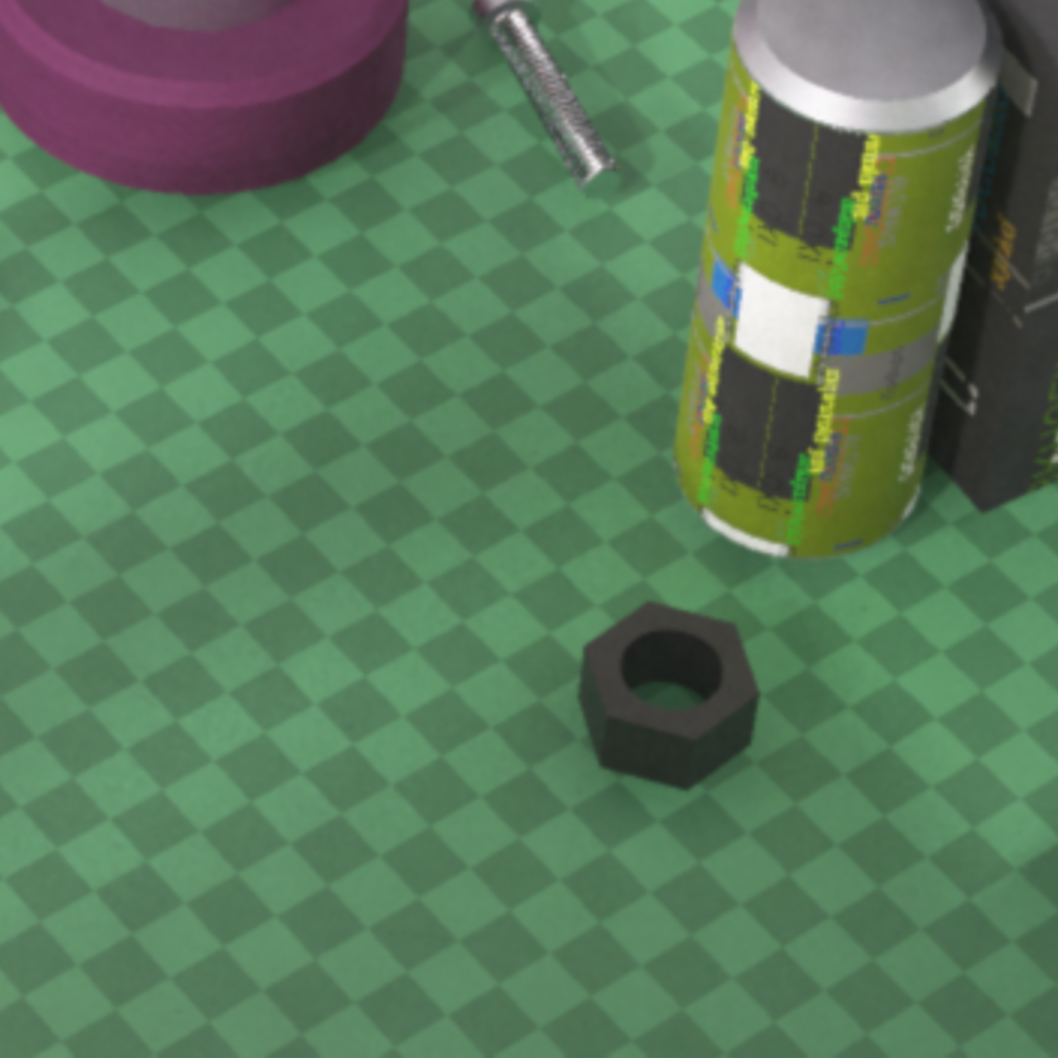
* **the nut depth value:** 99.9 cm.
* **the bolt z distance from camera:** 110.9 cm.
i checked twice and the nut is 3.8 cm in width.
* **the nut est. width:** 3.8 cm.
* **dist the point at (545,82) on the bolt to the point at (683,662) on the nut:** 18 cm.
